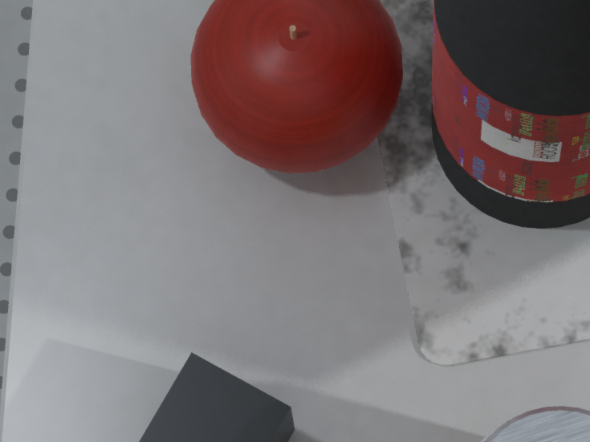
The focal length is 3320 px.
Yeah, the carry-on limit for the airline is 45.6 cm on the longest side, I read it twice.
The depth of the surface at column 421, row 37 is 134.8 cm.
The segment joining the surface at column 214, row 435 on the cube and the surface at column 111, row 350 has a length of 7.6 cm.
